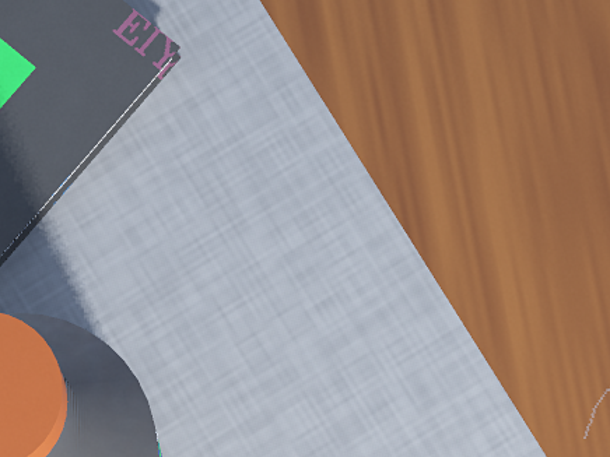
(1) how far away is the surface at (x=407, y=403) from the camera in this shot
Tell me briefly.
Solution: The distance between the lens and the surface at (x=407, y=403) is 0.78m.
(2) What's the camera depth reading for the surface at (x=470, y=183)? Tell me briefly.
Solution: The surface at (x=470, y=183) is at a depth of 0.792m.
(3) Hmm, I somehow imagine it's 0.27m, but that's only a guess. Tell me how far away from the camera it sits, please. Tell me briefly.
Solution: The surface at (x=470, y=183) has a depth from the camera of 0.792m.
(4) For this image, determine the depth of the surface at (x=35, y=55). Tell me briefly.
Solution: The camera is separated from the surface at (x=35, y=55) by 0.783m.
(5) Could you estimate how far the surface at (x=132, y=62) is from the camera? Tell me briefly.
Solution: Measured from the camera, the surface at (x=132, y=62) is 0.784m away.
